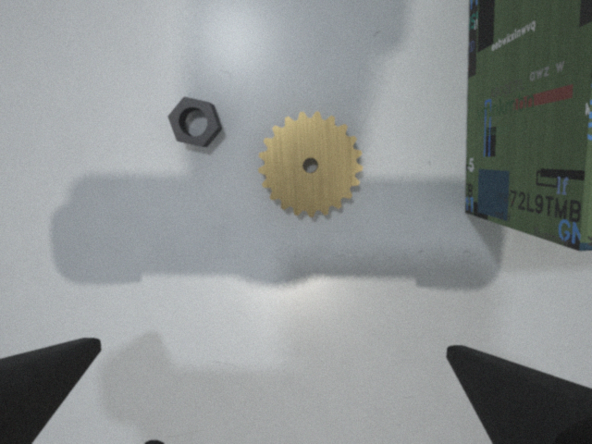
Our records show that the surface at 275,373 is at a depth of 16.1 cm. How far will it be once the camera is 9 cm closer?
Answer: 7.1 cm
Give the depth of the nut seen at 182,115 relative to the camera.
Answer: 13.7 cm
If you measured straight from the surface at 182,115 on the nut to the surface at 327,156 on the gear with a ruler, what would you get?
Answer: 5.5 cm
